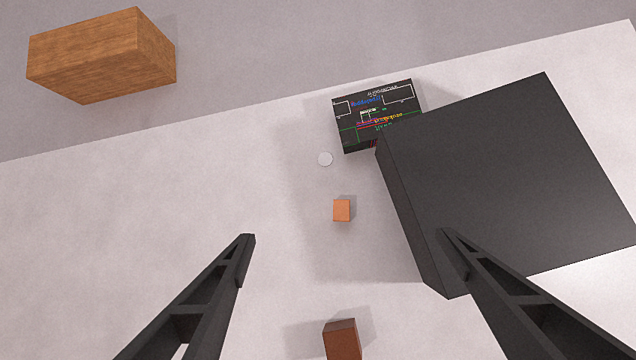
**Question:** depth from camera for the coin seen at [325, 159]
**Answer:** Estimated at 14.8 inches.

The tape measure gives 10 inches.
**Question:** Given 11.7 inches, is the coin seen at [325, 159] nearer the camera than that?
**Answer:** yes

